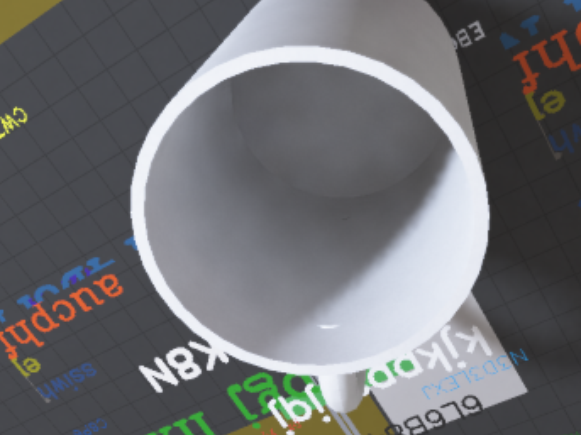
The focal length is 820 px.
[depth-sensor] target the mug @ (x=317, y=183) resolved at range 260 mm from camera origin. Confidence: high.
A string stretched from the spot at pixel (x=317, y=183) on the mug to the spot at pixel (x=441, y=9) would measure 63 mm.
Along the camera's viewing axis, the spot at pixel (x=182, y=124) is 185 mm out.
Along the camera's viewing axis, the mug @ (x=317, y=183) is 260 mm out.
